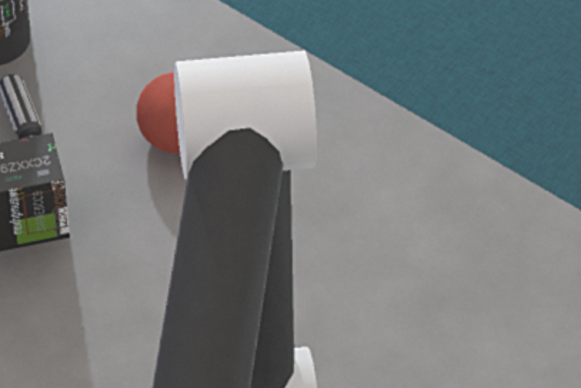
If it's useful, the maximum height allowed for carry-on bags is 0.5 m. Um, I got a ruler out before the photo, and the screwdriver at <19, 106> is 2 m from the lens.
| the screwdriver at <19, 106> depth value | 2 m. |
